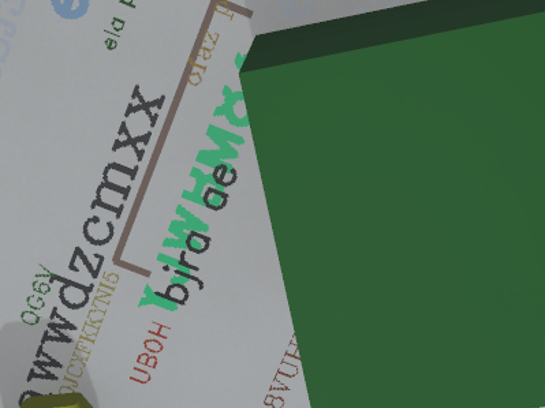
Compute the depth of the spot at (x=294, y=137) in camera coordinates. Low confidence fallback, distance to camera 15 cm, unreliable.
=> Its depth is about 13.6 cm.
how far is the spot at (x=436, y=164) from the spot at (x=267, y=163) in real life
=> I'd say 2.4 cm.
